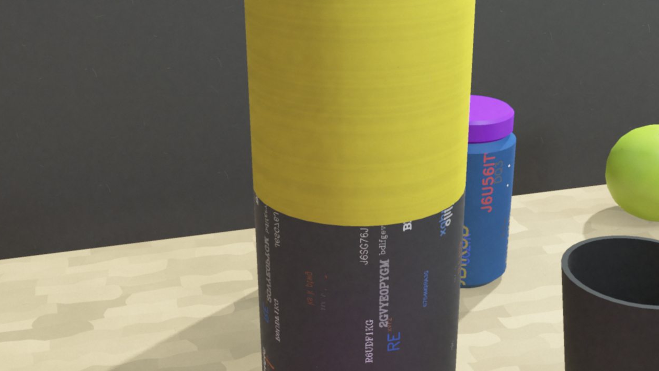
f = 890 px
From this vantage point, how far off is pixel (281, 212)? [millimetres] 341 mm.
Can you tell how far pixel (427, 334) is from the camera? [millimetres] 358 mm.
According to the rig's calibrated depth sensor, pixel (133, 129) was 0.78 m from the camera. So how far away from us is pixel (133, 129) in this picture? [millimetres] 780 mm.
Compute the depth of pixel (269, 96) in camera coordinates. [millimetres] 343 mm.
